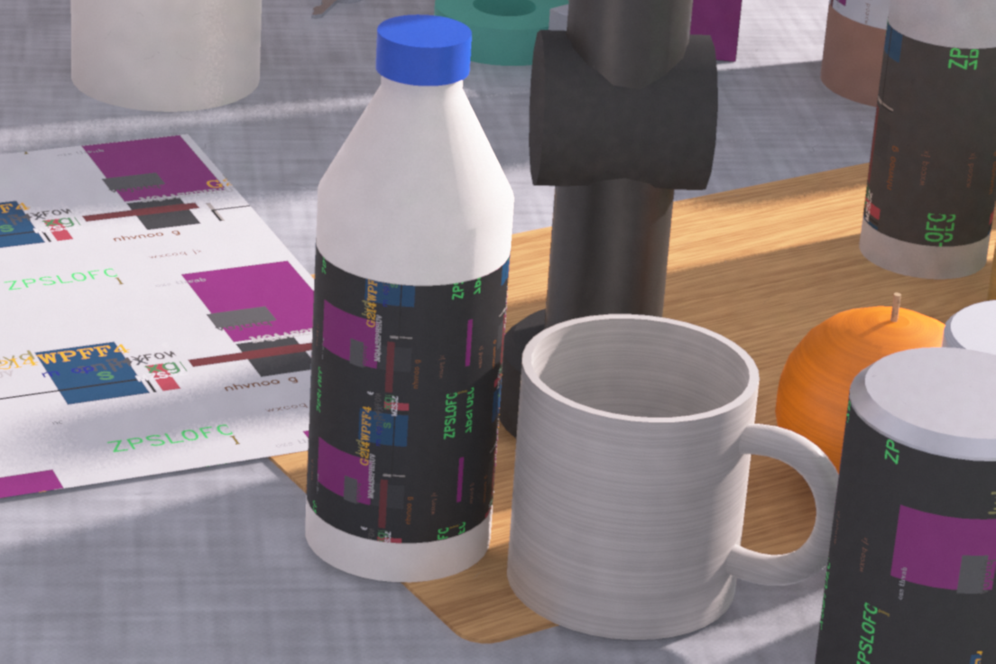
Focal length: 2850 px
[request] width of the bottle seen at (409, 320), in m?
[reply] 0.063 m
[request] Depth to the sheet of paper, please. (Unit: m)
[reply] 1.116 m
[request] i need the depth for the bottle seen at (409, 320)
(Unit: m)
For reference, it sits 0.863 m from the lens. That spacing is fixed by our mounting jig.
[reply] 0.863 m
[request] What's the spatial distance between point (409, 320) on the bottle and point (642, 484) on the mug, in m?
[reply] 0.086 m
